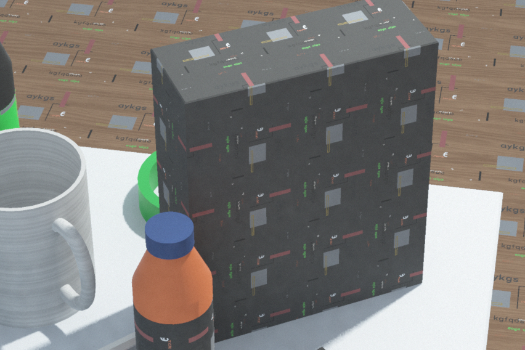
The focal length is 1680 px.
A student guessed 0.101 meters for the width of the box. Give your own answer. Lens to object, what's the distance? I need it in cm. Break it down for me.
Physical size ≈ 18.7 cm
Edge pixels: (159, 201), (431, 138)
Size in pixels = √((431 − 159)² + (201 − 138)²) = 279 px
Distance = focal length × physical size ÷ size in pixels = 1680 × 18.7 ÷ 279 = 112.6 cm
